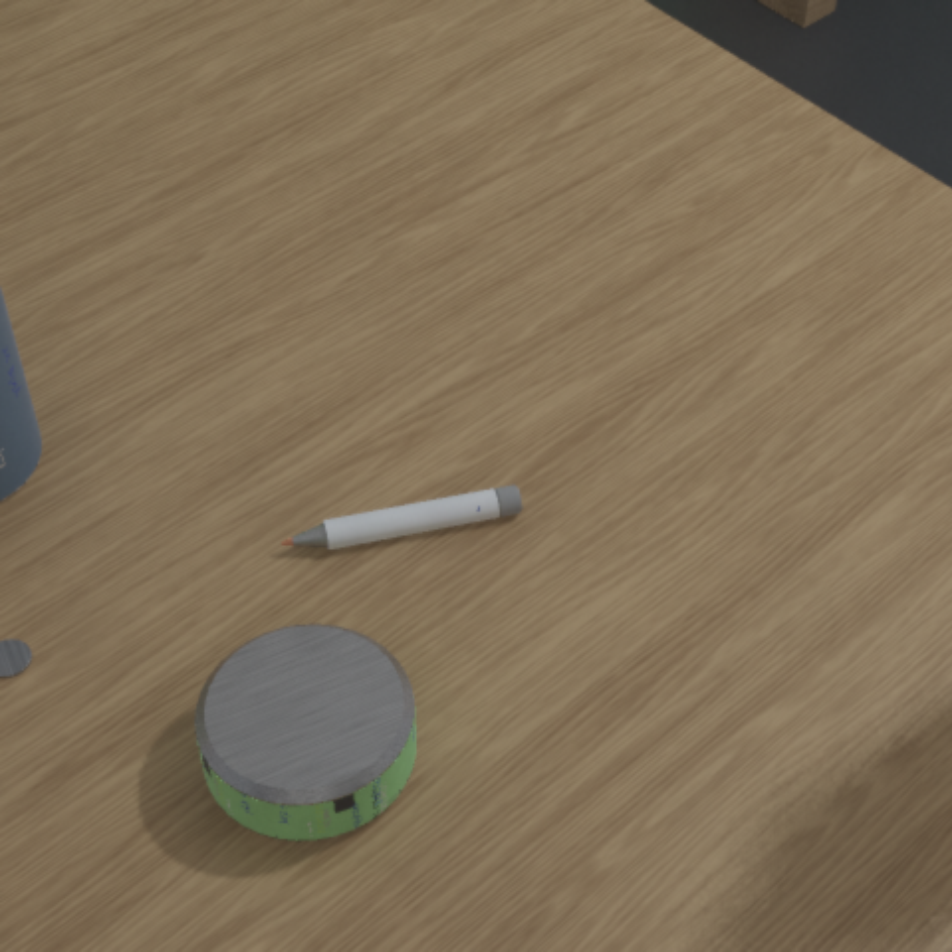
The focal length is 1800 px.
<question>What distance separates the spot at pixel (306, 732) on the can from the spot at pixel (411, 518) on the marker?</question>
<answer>13.5 cm</answer>
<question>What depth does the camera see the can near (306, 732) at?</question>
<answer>69.5 cm</answer>
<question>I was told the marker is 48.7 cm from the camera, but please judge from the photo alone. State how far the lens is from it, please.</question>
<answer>80.1 cm</answer>
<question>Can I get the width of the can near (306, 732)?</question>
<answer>8.3 cm</answer>
